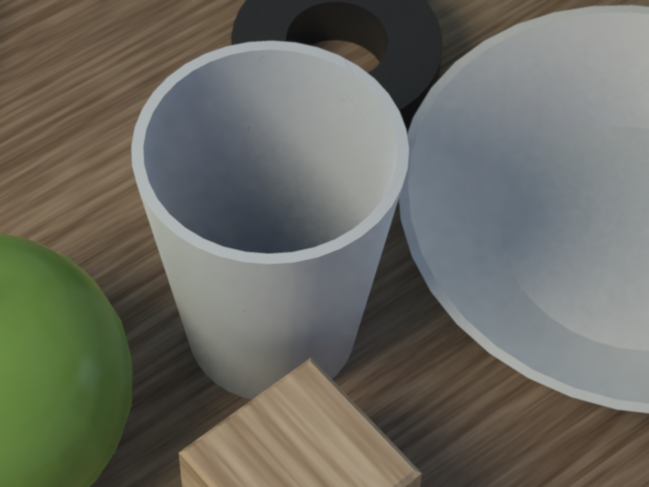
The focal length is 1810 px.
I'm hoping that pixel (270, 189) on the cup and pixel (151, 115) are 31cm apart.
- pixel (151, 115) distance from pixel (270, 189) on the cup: 6cm
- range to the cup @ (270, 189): 52cm
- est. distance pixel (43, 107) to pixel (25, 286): 13cm
